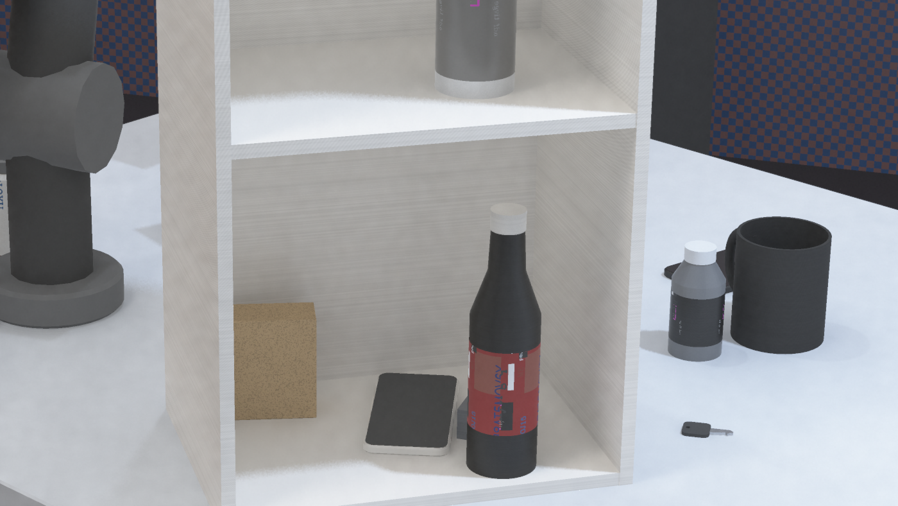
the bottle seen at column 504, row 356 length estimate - 24 cm
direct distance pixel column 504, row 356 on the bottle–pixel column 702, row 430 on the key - 25 cm
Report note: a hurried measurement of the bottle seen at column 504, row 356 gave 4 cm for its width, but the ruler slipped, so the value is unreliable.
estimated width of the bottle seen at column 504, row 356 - 6 cm
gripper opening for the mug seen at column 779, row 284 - 9 cm
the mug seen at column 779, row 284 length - 14 cm
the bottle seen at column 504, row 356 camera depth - 212 cm
